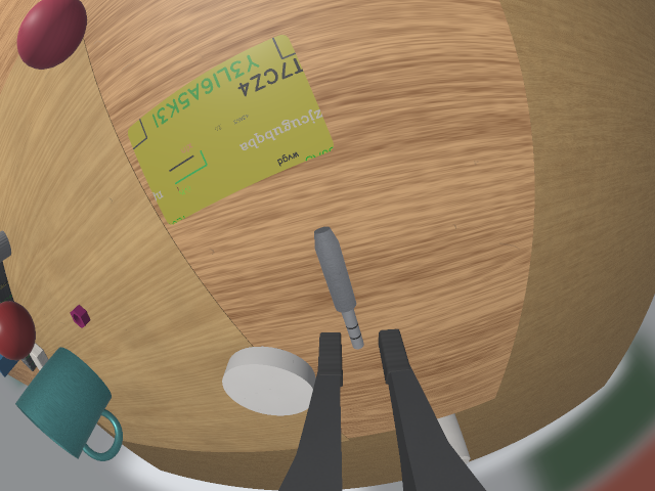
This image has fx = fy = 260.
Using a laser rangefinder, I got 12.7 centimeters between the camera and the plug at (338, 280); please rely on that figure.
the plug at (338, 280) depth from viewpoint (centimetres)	12.7
